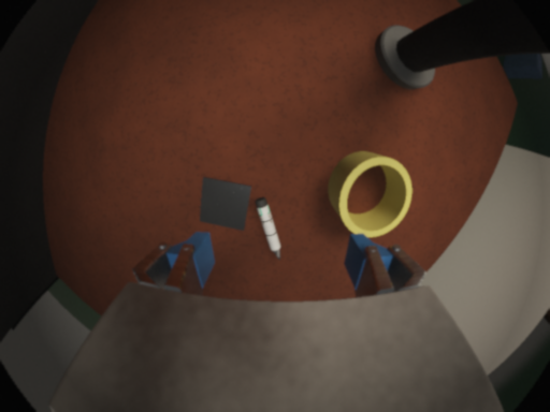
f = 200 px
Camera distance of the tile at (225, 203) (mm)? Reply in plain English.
240 millimetres from the camera.
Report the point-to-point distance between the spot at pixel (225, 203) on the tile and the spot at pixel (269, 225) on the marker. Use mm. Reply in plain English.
Just about 62 millimetres.
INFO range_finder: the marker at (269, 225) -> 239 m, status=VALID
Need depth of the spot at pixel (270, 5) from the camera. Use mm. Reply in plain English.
About 148 millimetres from the camera.
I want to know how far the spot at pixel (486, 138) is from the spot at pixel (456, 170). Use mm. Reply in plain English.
About 118 millimetres.
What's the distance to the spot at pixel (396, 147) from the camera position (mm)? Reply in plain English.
It's 213 millimetres away.
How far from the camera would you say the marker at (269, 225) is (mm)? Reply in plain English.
About 239 millimetres, going by the photo. Is 239 m a typo?
